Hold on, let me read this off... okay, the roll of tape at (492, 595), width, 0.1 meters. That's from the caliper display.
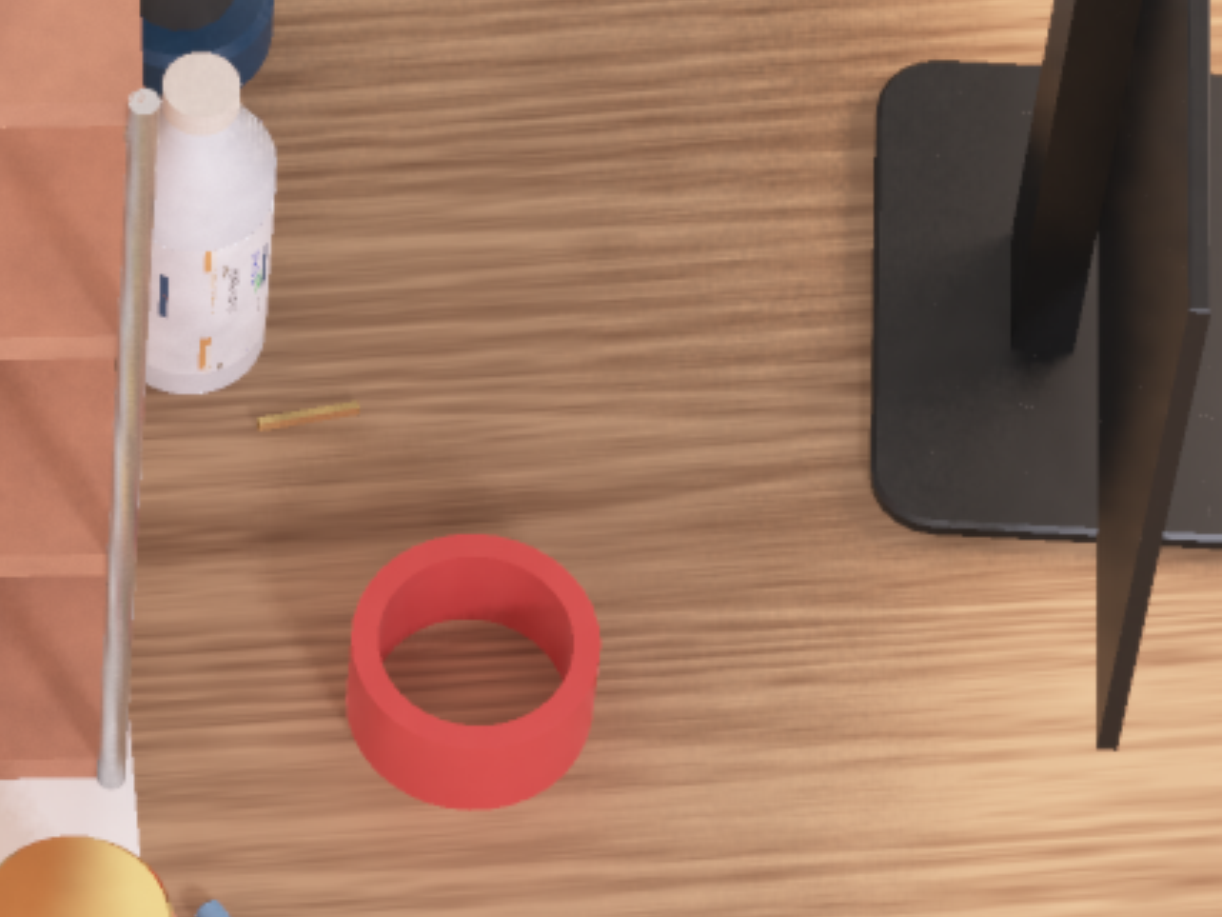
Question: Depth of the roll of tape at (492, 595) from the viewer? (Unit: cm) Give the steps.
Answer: Physical size ≈ 10.0 cm (as stated)
Edge pixels: (349, 661), (596, 683)
Apparent size = √((596 - 349)² + (683 - 661)²) = 248 px
Focal length ≈ 10710 px
Distance from the camera = focal length × physical size / apparent size = 10710 × 10.0 / 248 = 431.9 cm
